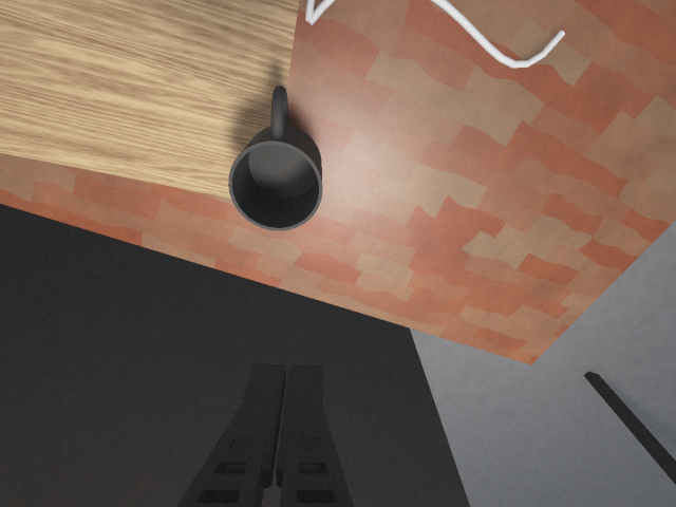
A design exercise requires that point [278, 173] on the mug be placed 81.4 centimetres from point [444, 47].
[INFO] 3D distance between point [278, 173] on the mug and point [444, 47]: 19.5 centimetres
